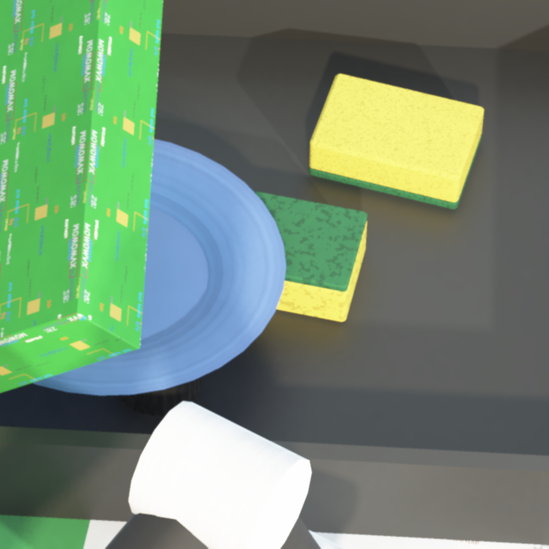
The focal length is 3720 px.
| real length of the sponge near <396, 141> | 10 centimetres. |
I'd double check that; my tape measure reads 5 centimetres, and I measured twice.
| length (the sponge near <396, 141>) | 5 centimetres. |
